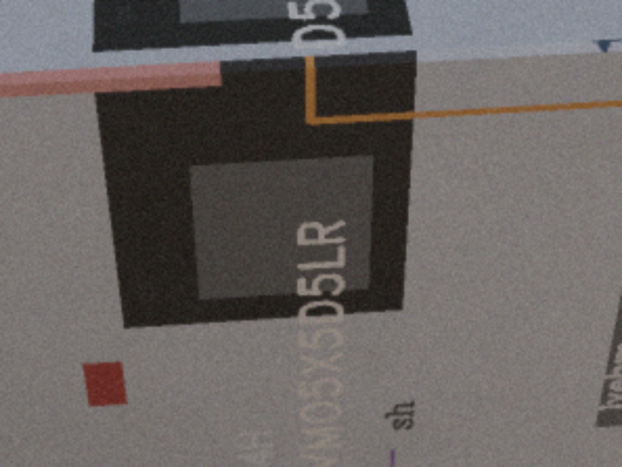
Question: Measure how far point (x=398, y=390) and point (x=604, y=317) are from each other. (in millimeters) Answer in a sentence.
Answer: The distance from point (x=398, y=390) to point (x=604, y=317) is 25mm.

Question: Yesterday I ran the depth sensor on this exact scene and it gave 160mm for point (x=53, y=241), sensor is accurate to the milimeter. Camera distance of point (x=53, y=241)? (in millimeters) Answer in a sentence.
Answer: Along the camera's viewing axis, point (x=53, y=241) is 160mm out.

